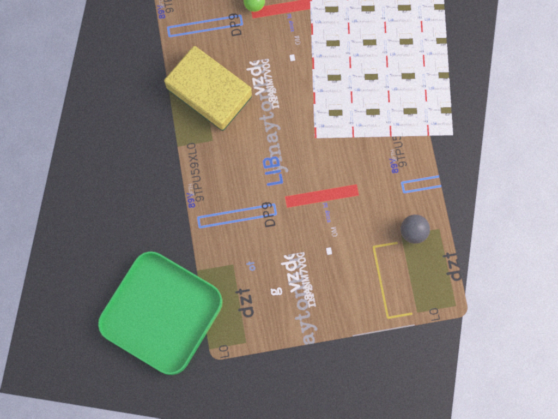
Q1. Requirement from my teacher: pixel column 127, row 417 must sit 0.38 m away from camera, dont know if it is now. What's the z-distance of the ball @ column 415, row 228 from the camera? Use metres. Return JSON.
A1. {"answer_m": 1.39}

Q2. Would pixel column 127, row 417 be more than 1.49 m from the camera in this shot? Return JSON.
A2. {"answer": true}

